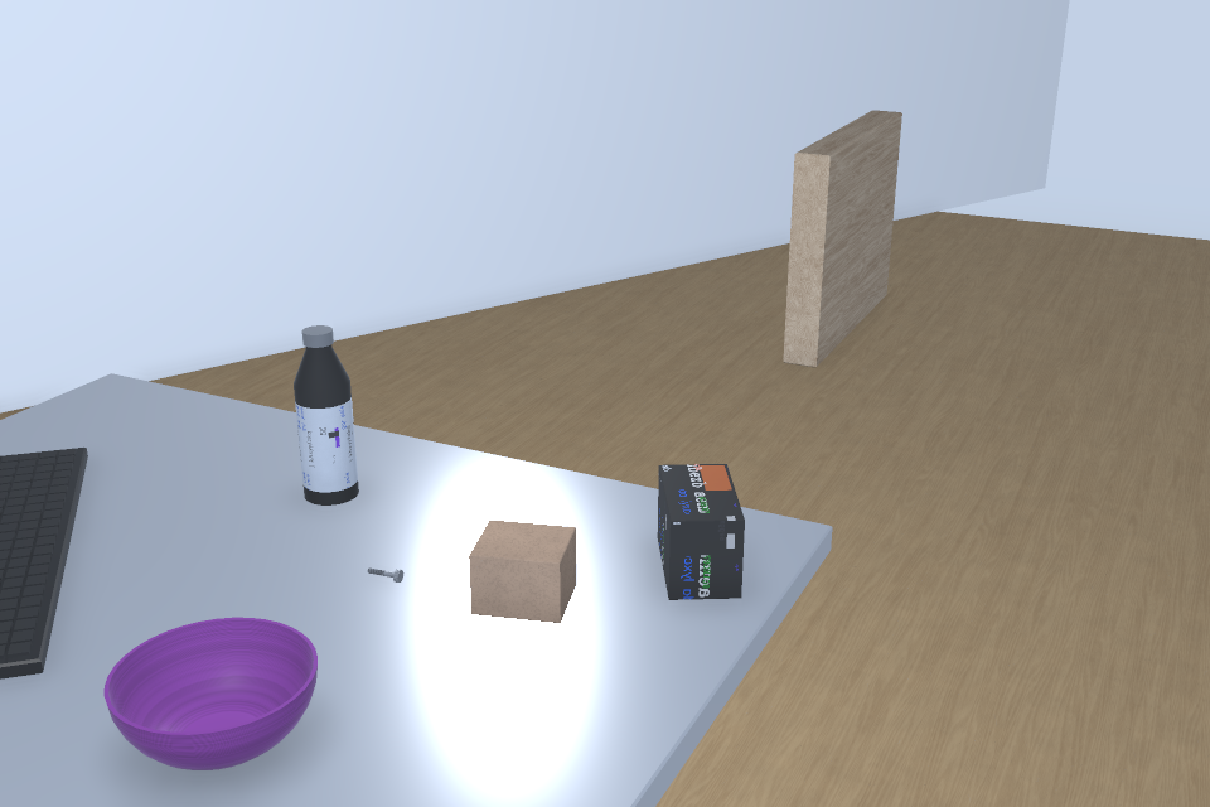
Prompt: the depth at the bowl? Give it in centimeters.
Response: Somewhere near 100cm.

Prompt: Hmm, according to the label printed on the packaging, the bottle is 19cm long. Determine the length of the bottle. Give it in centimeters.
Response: According to the information above, 19cm.

